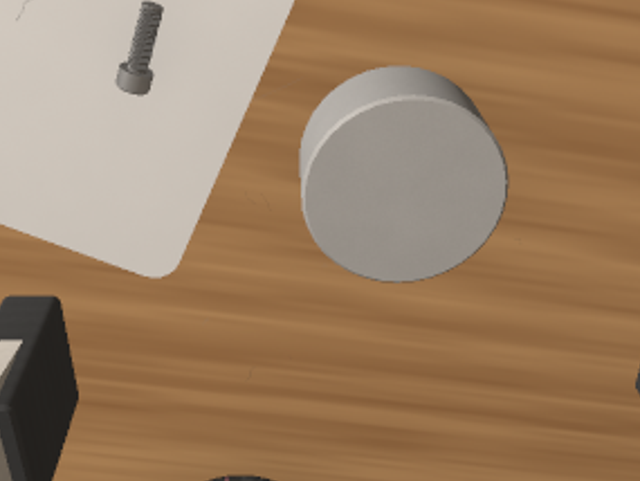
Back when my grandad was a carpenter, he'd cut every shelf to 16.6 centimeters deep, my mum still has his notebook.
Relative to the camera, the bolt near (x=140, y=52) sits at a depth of 20.7 centimeters.
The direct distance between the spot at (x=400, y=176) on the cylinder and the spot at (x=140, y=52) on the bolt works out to 7.5 centimeters.
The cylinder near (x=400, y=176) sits 20.7 centimeters from the camera.
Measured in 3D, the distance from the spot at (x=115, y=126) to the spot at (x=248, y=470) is 13.8 centimeters.
